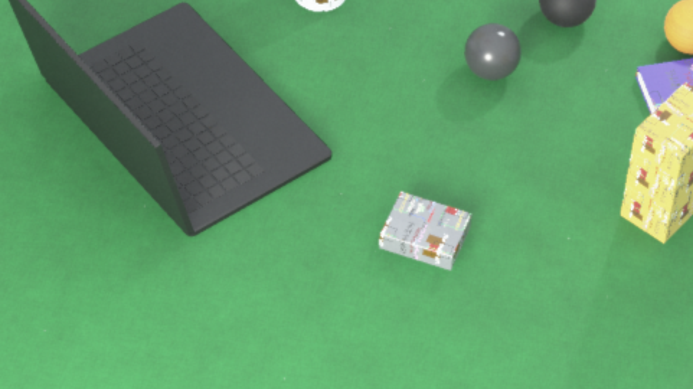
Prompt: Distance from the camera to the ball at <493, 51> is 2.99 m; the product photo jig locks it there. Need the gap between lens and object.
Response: 2.99 m.

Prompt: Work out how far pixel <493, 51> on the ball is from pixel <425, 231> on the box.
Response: 0.27 m.

